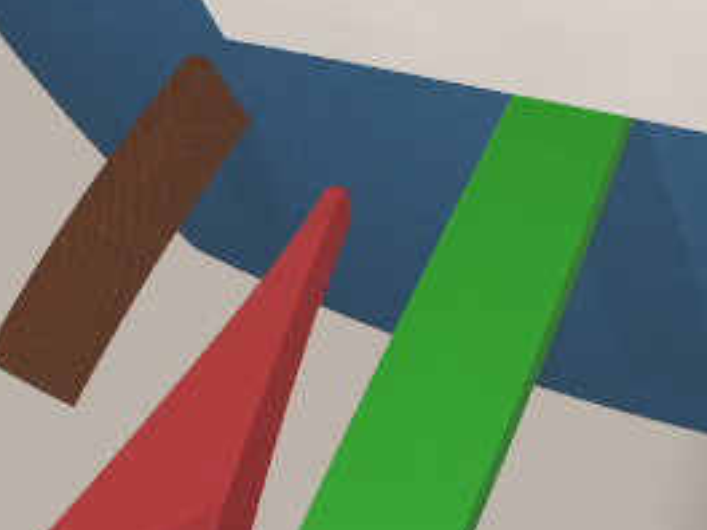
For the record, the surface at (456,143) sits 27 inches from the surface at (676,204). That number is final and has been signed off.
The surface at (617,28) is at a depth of 8.5 inches.
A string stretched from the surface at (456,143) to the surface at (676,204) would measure 27 inches.
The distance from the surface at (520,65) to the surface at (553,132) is 46.9 inches.
